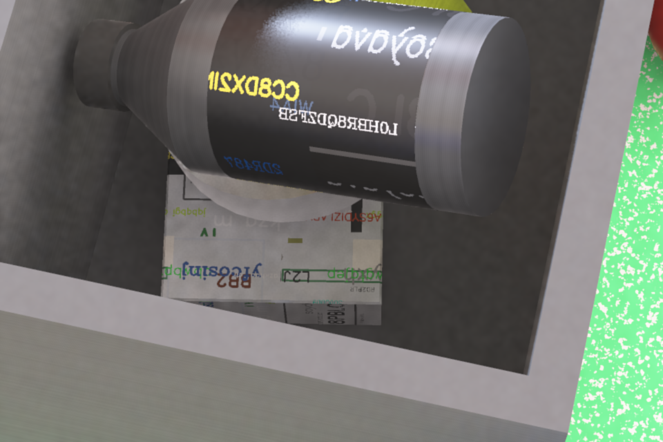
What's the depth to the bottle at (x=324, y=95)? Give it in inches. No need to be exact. 27
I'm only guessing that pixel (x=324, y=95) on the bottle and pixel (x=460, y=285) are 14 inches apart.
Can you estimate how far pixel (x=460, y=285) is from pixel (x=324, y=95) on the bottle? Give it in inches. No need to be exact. 8
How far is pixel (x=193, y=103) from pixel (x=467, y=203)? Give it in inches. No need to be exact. 4
